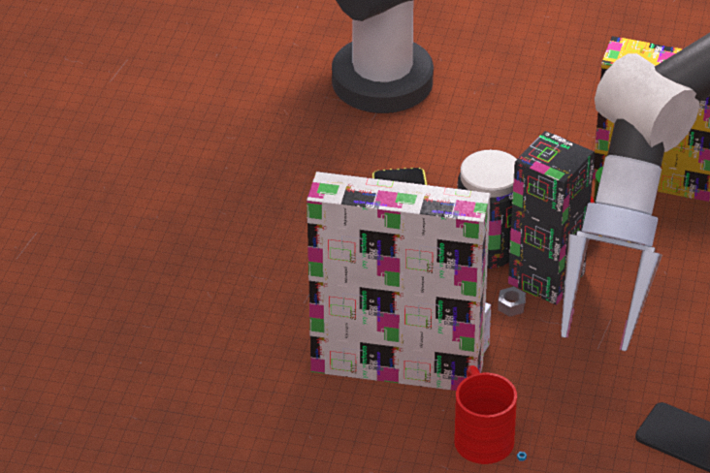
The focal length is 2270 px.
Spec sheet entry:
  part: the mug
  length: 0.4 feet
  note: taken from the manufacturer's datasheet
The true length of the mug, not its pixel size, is 0.4 feet.
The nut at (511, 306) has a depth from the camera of 10.8 feet.
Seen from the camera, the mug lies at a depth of 9.9 feet.
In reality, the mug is 0.3 feet wide.
